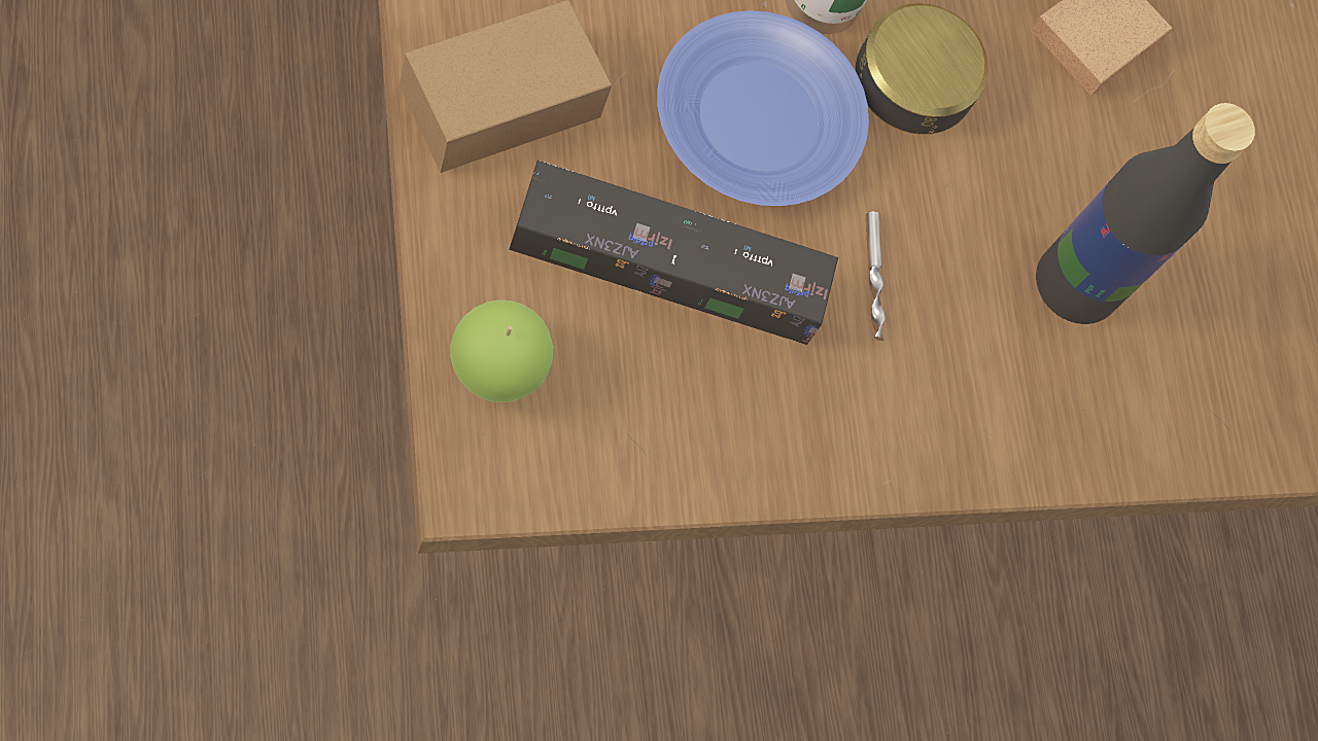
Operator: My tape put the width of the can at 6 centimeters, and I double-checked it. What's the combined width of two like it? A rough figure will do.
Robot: It works out to 12 centimeters.
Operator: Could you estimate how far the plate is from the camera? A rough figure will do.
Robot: The depth is 102 centimeters.
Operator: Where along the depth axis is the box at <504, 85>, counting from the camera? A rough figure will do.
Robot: The camera is 96 centimeters from the box at <504, 85>.
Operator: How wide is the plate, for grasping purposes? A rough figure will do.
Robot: 10 centimeters
